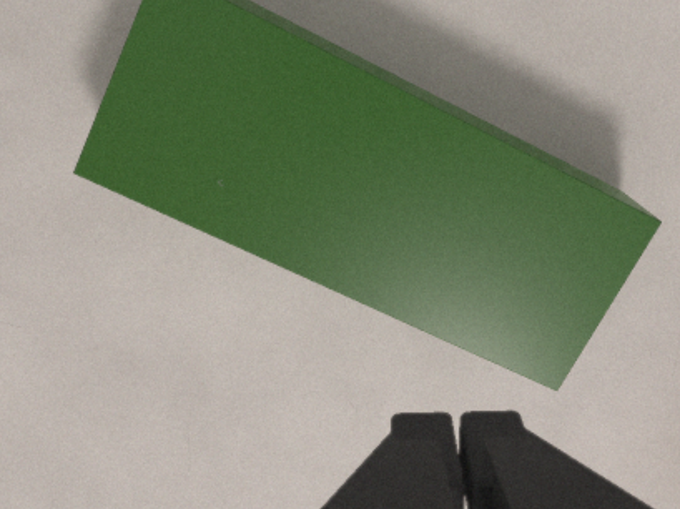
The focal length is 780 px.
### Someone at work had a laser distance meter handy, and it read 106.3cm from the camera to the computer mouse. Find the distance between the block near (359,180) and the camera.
Approx. 18.4cm

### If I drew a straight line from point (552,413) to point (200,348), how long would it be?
Approx. 10.9cm

